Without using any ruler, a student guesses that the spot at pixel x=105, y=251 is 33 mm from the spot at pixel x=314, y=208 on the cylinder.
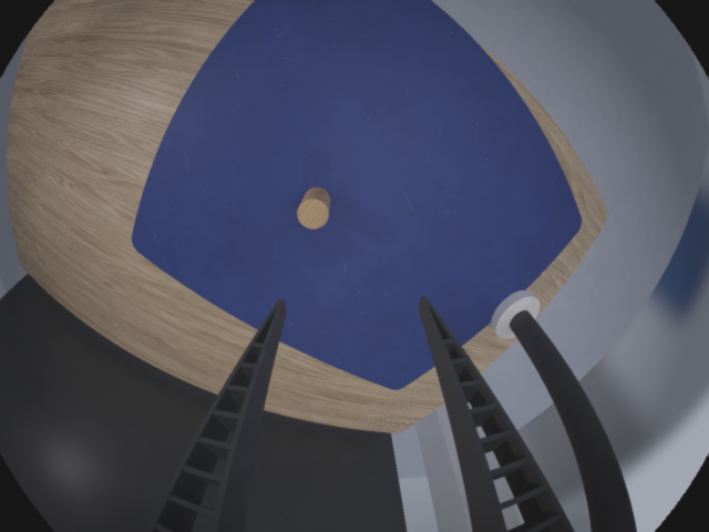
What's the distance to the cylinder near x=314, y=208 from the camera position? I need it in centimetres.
20.2 cm

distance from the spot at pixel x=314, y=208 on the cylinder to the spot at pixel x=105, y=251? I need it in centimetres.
35.2 cm

